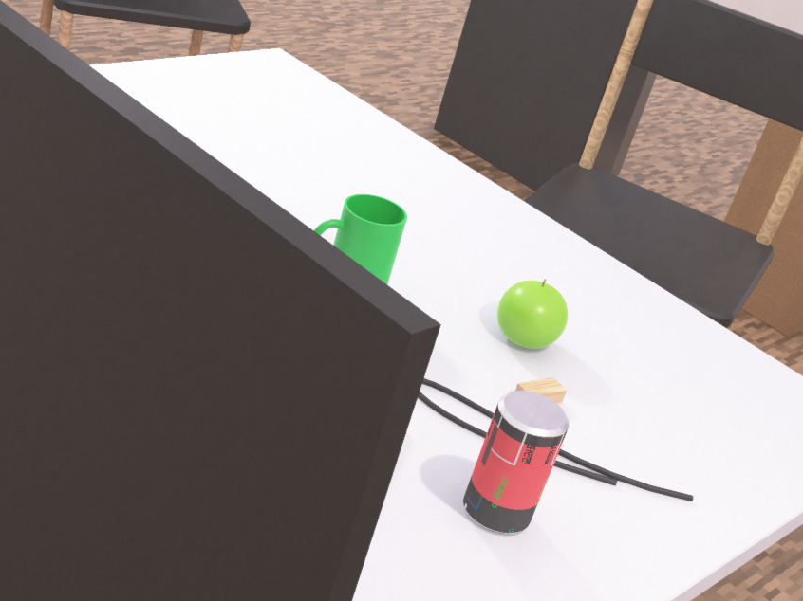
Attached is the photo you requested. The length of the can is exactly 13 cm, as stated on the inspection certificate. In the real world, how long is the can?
13 cm
